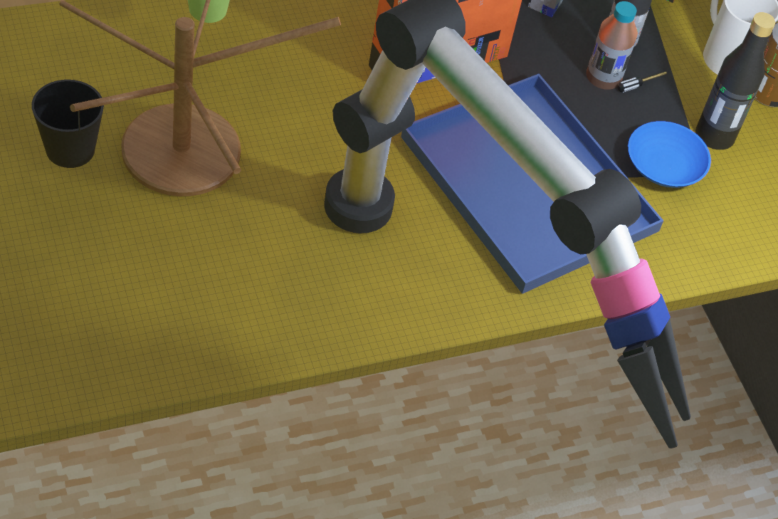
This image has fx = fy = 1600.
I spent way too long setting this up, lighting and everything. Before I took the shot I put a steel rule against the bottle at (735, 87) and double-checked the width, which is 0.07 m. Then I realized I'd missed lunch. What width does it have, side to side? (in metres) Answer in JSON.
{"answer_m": 0.07}
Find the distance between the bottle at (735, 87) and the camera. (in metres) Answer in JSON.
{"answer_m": 2.67}
